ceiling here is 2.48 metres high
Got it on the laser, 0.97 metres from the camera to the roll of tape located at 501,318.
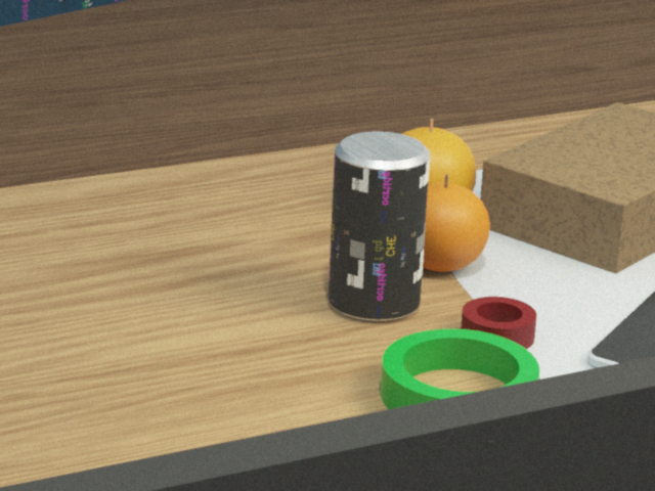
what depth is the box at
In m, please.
It's 1.04 metres away.

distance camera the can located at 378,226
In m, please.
Depth: 0.95 metres.

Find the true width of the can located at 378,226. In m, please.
0.05 metres wide.

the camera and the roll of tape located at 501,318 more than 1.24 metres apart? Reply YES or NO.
NO

